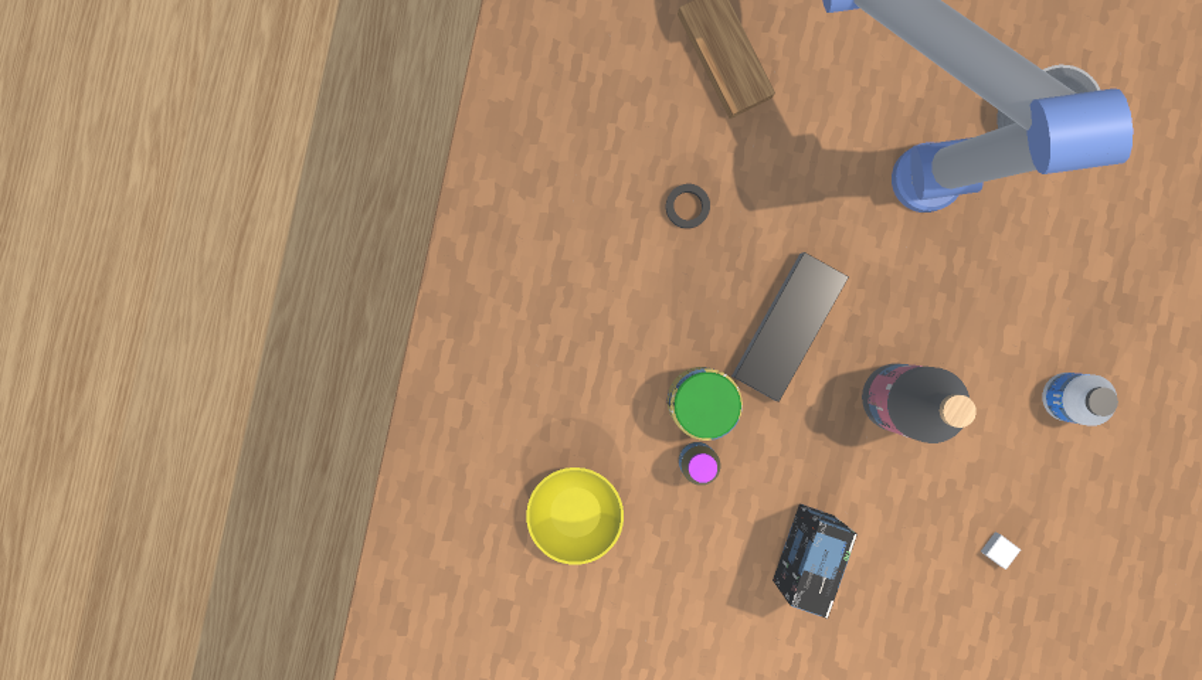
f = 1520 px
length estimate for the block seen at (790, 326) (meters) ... 0.15
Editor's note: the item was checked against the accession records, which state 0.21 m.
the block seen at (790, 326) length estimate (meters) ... 0.21
